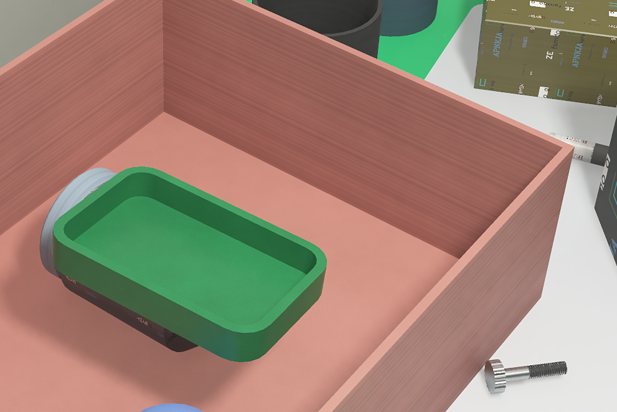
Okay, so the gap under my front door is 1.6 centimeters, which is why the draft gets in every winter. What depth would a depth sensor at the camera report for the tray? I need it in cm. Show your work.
Real span ≈ 13.7 cm
Edges: (76, 205), (300, 317)
Span in pixels = √((300 − 76)² + (317 − 205)²) = 250 px
Focal length ≈ 1450 px
Distance from the camera = focal length × real span / span in pixels = 1450 × 13.7 / 250 = 79.5 cm
